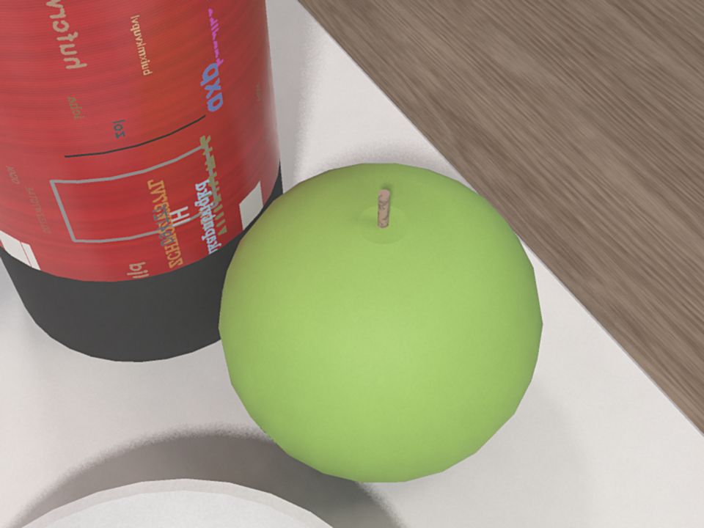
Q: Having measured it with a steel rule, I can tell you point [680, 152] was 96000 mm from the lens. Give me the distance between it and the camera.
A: It looks closer to 1641 mm, so I'd double-check that 96000 mm.
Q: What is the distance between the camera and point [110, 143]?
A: Depth: 204 mm.
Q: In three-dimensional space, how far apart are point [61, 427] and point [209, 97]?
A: About 110 mm, straight-line.
